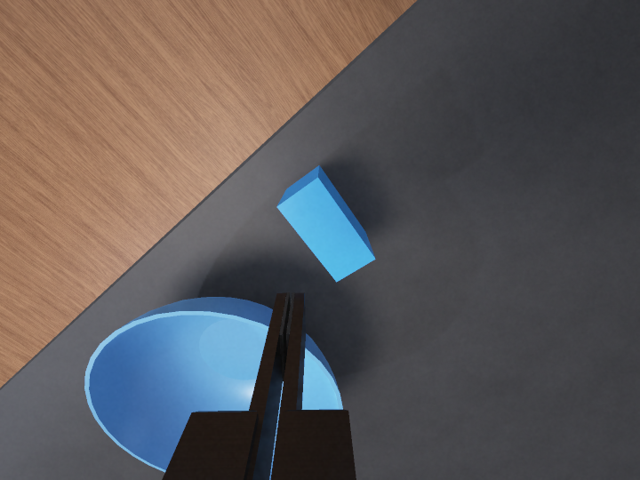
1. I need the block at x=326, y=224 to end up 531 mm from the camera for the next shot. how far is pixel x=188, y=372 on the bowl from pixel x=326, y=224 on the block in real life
212 mm
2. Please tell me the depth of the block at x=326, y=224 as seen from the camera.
163 mm
